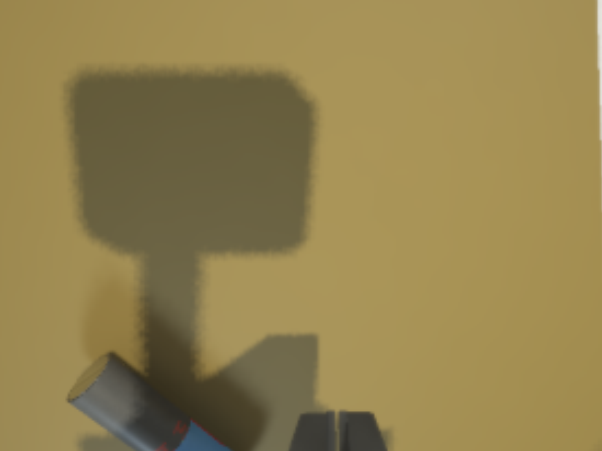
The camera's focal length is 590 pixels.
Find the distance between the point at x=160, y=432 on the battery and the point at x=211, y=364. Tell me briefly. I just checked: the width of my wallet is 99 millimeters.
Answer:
The point at x=160, y=432 on the battery and the point at x=211, y=364 are 25 millimeters apart.
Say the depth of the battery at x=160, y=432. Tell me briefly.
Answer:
Seen from the camera, the battery at x=160, y=432 lies at a depth of 180 millimeters.
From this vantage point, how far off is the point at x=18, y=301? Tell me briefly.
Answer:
Along the camera's viewing axis, the point at x=18, y=301 is 179 millimeters out.
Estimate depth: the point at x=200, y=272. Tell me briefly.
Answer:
The point at x=200, y=272 is at a depth of 172 millimeters.
